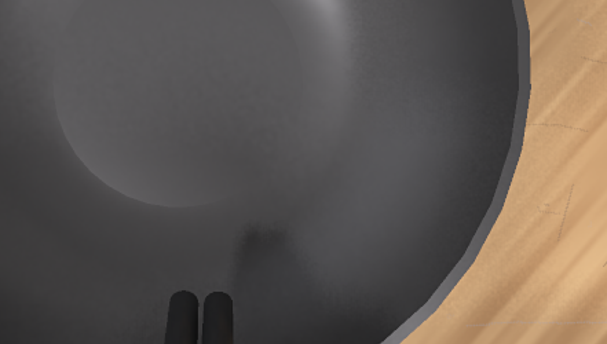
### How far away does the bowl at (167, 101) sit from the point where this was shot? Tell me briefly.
The depth of the bowl at (167, 101) is 22.3 cm.

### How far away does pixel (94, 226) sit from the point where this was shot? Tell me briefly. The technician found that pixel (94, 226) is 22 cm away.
The range from the camera to pixel (94, 226) is 22 cm.

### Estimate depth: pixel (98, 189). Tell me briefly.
The distance between the lens and pixel (98, 189) is 22.1 cm.

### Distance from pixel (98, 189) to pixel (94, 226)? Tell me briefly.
The straight-line distance between pixel (94, 226) and pixel (98, 189) is 1 cm.

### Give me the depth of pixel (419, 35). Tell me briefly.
The depth of pixel (419, 35) is 22.2 cm.

